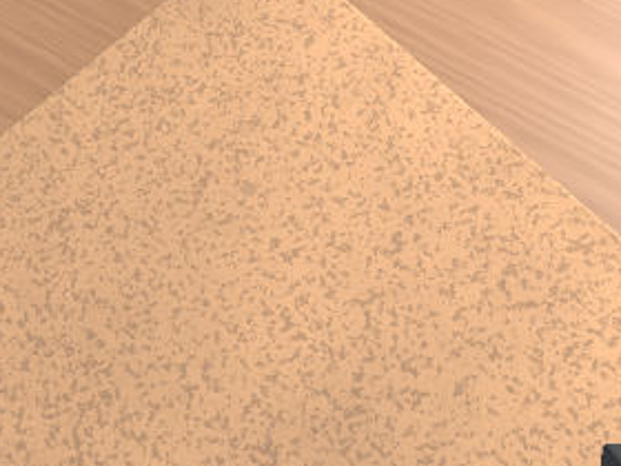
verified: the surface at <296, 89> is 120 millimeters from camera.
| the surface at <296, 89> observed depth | 120 millimeters |
